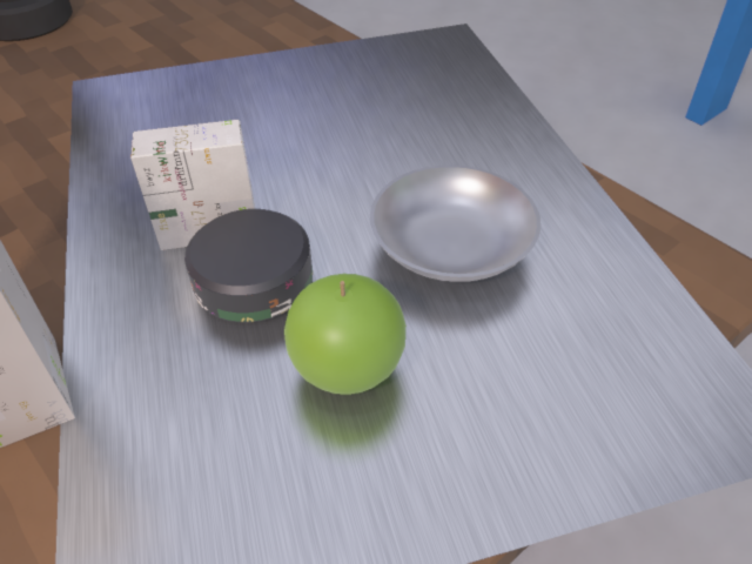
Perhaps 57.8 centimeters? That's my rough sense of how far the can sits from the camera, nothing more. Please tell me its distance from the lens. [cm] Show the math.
True size ≈ 8.3 cm
Opposite edges: (186, 265), (311, 265)
Size in pixels = 311 − 186 = 125 px
Focal length ≈ 690 px
Distance from the camera = focal length × true size ÷ size in pixels = 690 × 8.3 ÷ 125 = 45.8 cm
